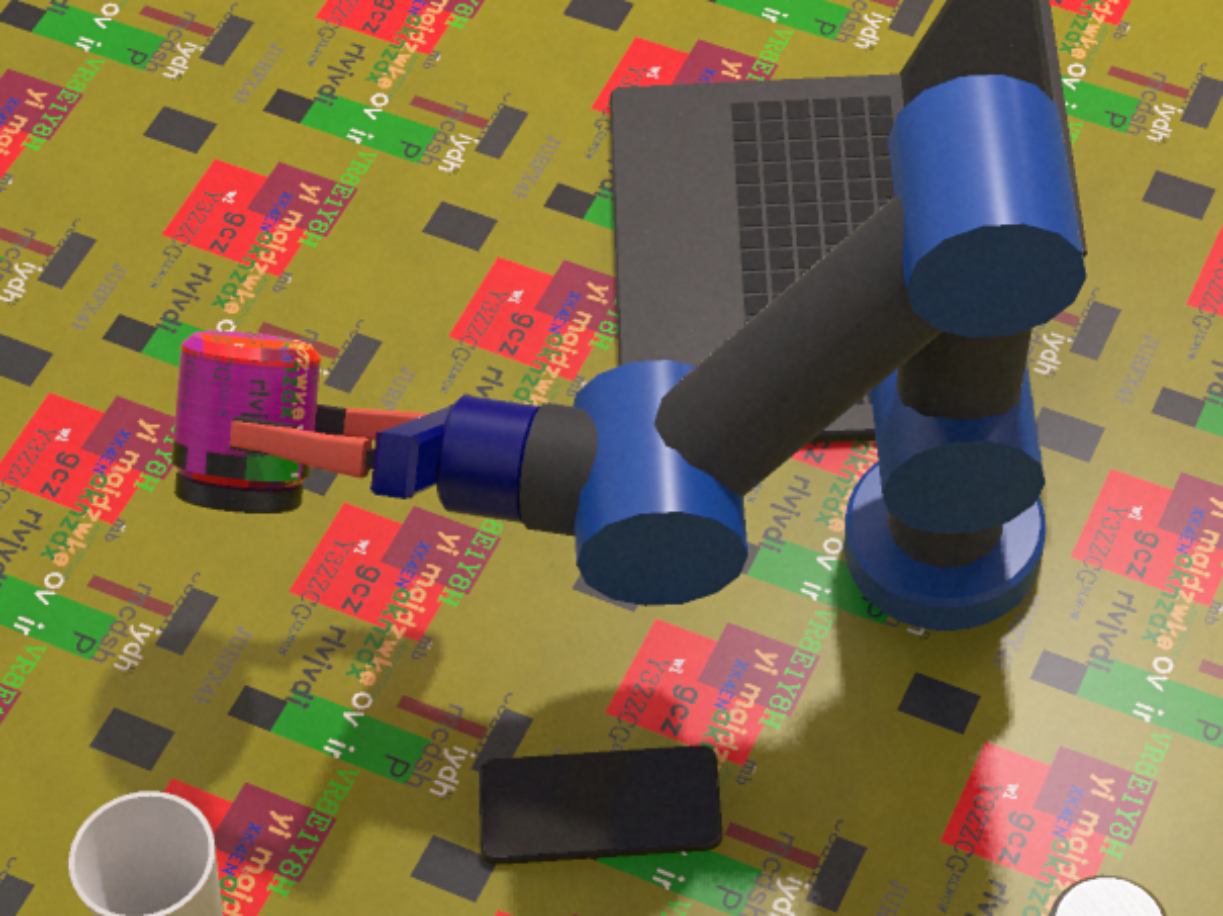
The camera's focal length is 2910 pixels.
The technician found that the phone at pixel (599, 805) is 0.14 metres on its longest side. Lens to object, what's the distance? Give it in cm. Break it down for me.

Real size = 14.0 cm (your figure)
Edges: (480, 812), (718, 796)
Apparent size = √((718 - 480)² + (812 - 796)²) = 239 px
Distance from the camera = focal length × real size / apparent size = 2910 × 14.0 / 239 = 170.5 cm
